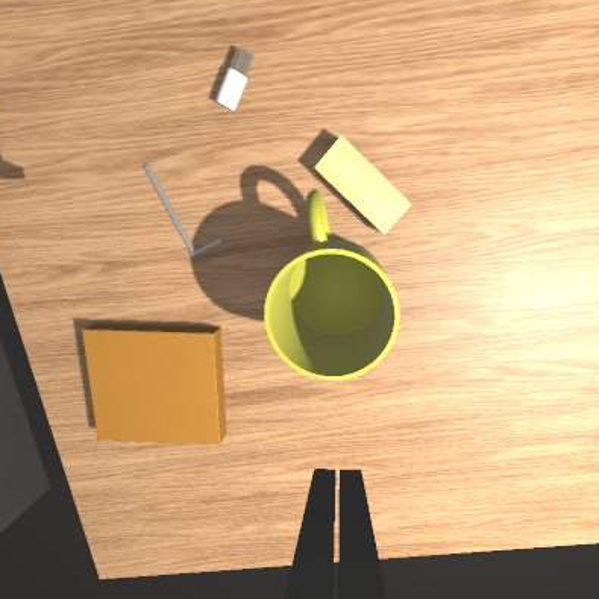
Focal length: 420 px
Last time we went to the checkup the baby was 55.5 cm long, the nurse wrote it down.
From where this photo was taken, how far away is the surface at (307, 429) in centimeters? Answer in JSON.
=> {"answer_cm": 38.4}
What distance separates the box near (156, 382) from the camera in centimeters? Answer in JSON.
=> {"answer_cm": 36.7}
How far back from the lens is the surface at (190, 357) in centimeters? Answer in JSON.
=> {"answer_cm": 35.9}
